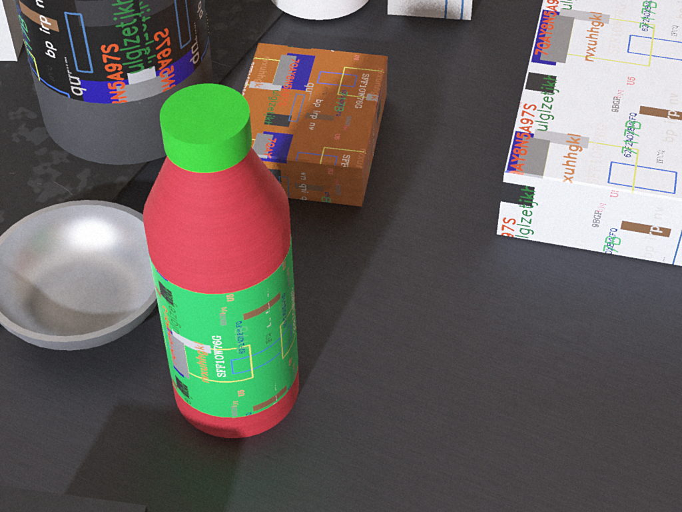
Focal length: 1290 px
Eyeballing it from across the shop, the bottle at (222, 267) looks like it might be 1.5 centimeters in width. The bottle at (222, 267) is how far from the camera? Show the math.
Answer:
Physical span ≈ 5.1 cm
Edge pixels: (151, 272), (291, 248)
Span in pixels = √((291 − 151)² + (272 − 248)²) = 142 px
Depth = focal length × physical span / span in pixels = 1290 × 5.1 / 142 = 46.3 cm
